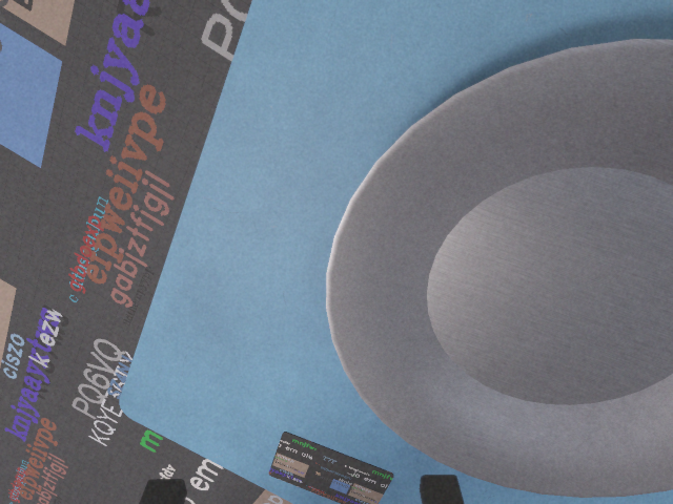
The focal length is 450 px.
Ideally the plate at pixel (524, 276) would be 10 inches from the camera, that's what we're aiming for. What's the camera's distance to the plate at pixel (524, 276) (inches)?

9.1 inches.

